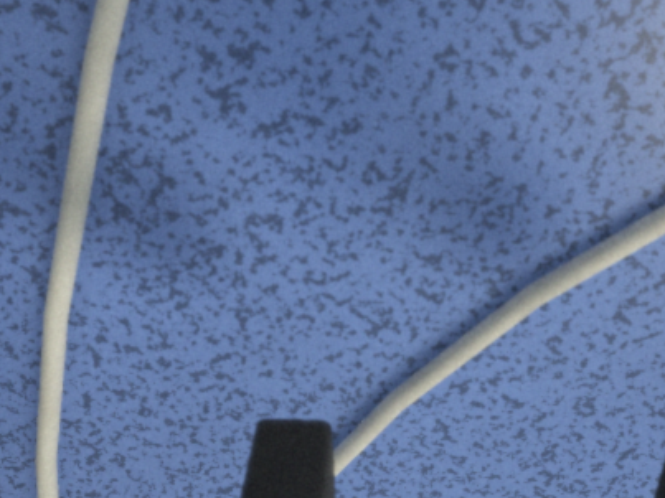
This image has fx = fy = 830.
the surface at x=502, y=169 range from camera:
0.11 m.
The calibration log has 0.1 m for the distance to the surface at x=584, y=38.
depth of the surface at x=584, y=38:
0.1 m.
